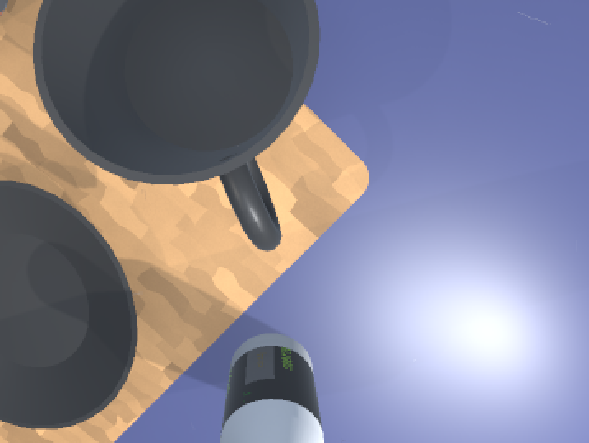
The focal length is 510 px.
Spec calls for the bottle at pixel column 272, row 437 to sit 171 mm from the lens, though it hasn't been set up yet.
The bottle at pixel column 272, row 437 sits 180 mm from the camera.
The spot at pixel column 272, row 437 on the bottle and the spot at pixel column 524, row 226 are 174 mm apart.
